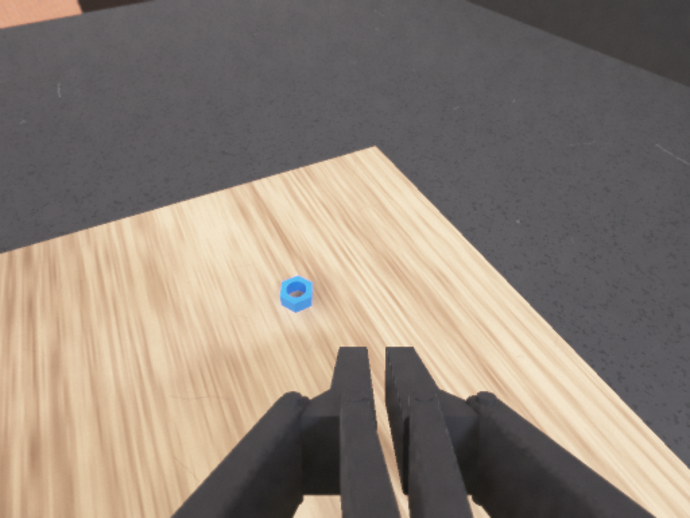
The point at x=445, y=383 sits 18.5 centimeters from the camera.
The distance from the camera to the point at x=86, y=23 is 46.1 centimeters.
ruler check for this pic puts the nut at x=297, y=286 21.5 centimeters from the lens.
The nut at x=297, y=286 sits 21.5 centimeters from the camera.
